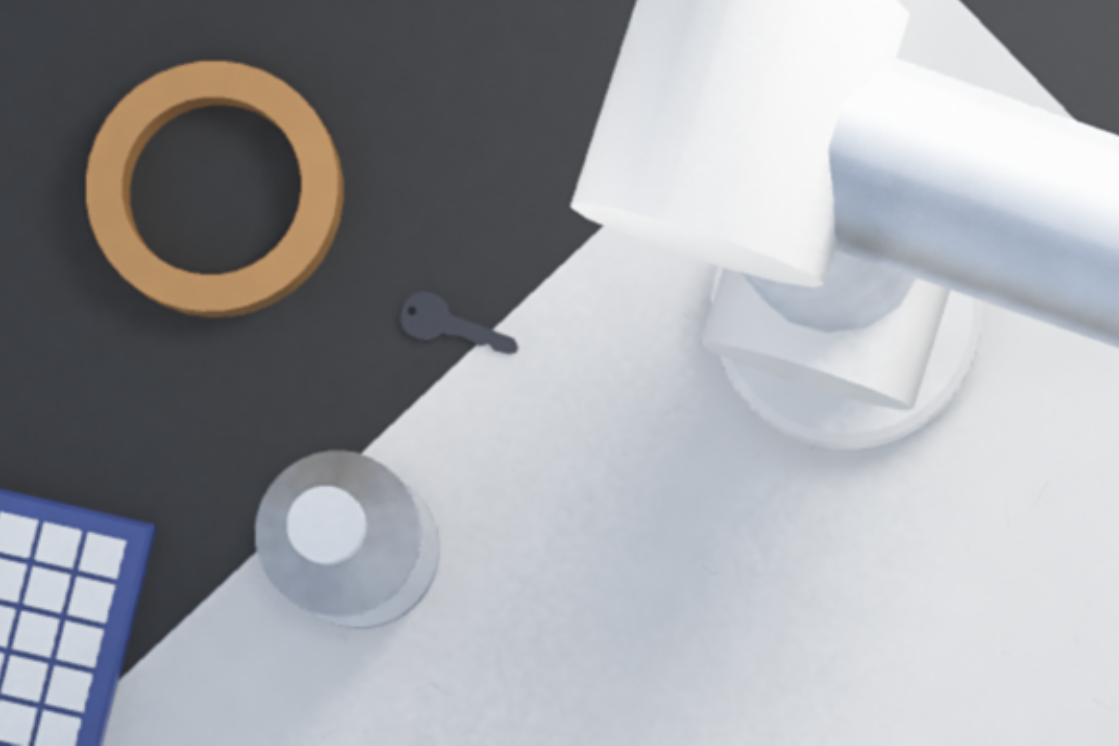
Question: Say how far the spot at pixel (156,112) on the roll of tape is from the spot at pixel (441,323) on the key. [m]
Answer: About 0.15m apart.

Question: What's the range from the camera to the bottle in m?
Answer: 2.22m or so.

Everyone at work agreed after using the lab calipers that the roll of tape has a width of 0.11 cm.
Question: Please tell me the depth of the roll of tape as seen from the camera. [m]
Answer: The camera is 2.38m from the roll of tape.

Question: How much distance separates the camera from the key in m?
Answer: 2.39m or so.

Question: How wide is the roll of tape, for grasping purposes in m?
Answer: That 0.11 cm doesn't fit this picture. I'd estimate 0.11m.

